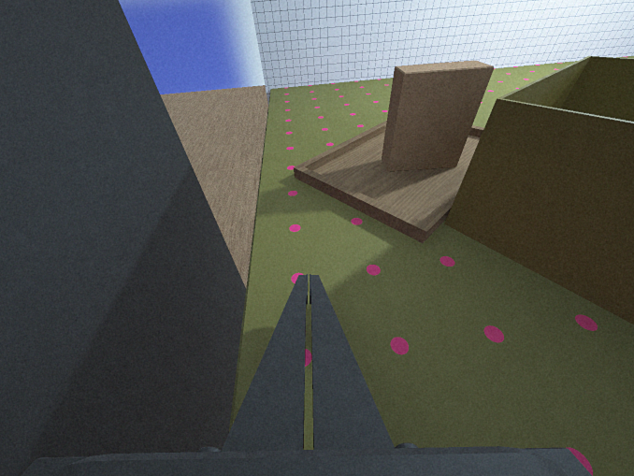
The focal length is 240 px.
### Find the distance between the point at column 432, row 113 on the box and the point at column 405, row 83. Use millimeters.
37 mm.

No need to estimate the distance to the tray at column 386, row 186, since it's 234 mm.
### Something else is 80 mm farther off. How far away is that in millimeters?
314 mm.

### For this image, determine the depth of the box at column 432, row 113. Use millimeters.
215 mm.

